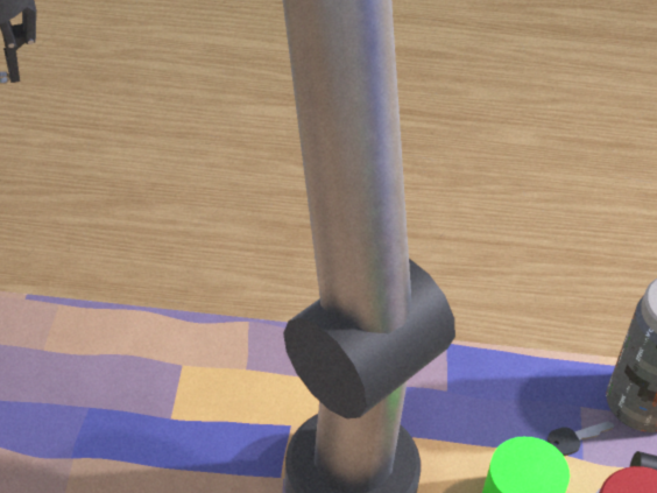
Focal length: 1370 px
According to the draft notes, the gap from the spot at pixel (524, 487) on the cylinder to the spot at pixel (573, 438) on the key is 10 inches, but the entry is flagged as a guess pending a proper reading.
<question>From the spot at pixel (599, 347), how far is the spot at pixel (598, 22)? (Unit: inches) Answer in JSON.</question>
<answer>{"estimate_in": 28.1}</answer>
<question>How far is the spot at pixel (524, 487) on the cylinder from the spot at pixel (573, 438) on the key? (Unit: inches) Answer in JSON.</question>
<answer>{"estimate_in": 4}</answer>
